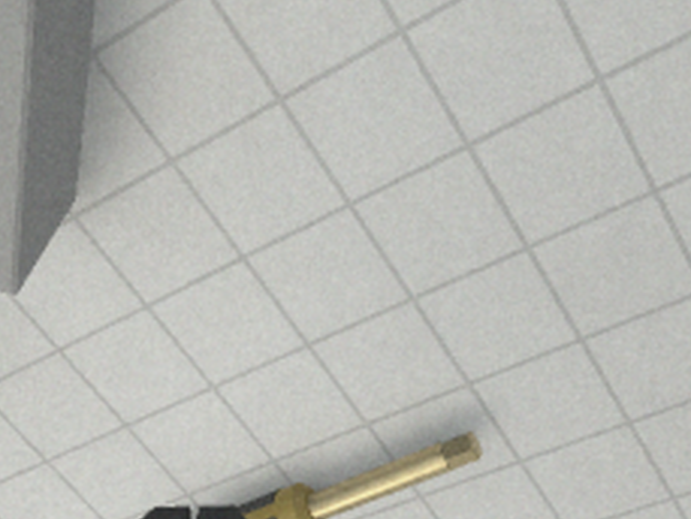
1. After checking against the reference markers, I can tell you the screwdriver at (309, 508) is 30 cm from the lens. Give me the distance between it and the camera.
30 cm
